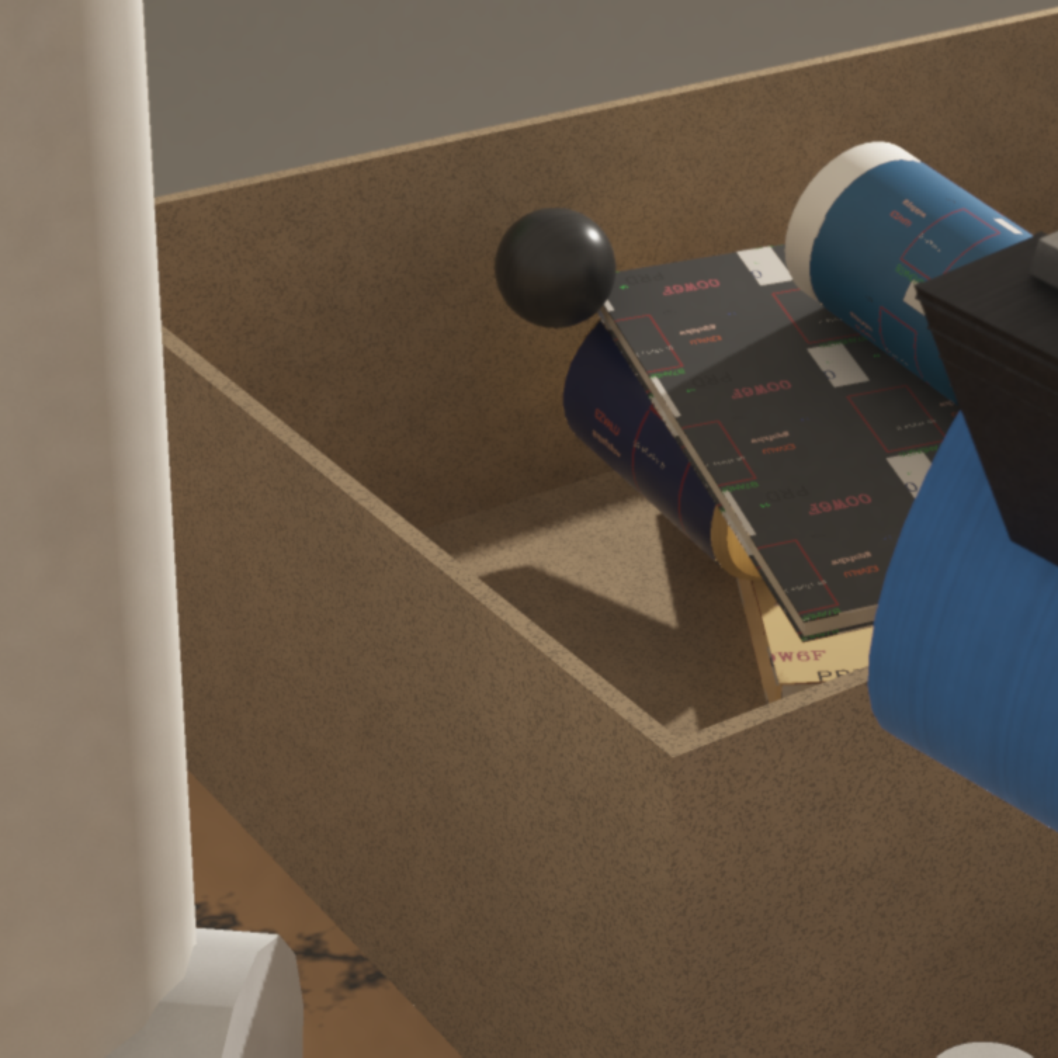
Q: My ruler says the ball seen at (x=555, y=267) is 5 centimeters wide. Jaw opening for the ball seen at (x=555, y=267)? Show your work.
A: True size ~ 5.0 cm, as given
So the width is 5.0 cm.
